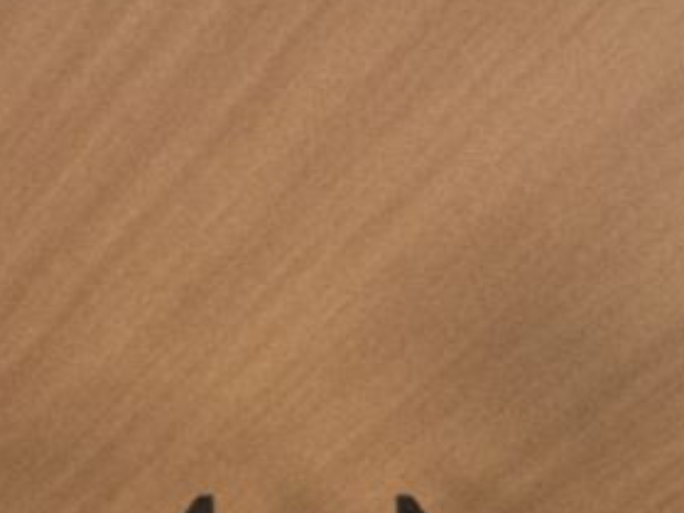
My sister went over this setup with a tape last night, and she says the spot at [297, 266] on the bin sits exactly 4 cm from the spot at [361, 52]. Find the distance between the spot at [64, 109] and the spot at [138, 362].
5.1 cm.
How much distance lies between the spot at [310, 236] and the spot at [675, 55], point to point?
7 cm.
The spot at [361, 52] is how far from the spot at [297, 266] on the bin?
4 cm.
